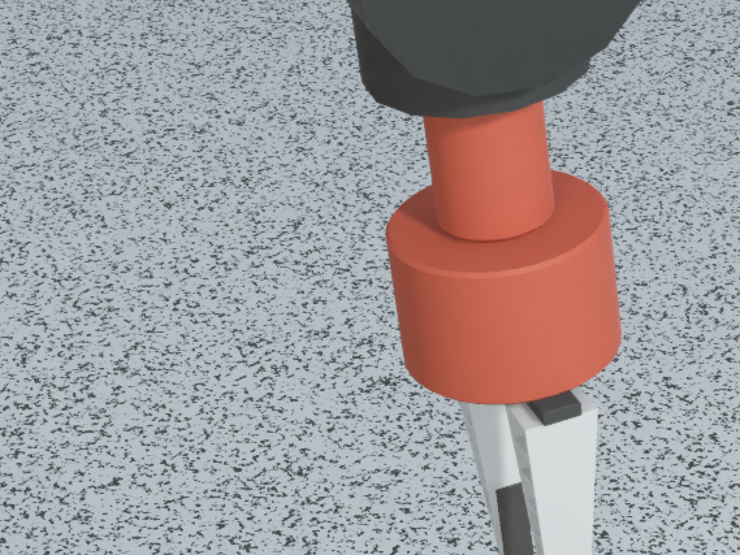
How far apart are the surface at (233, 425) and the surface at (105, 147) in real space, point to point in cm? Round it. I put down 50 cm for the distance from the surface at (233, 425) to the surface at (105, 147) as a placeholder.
Around 67 cm
